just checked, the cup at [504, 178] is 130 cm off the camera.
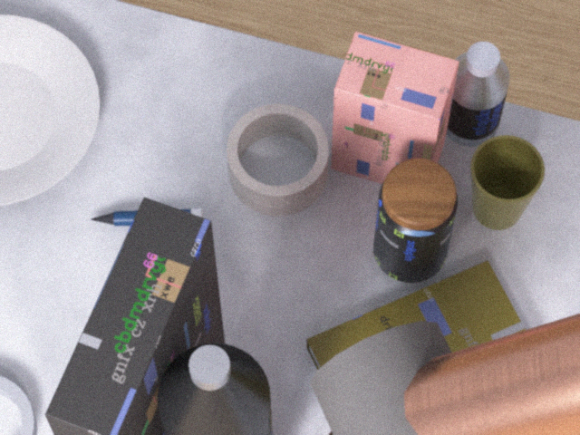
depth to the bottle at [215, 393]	101.3 cm
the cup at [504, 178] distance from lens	130 cm
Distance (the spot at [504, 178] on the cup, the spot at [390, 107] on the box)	14.6 cm
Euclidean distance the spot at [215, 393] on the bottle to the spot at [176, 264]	8.4 cm
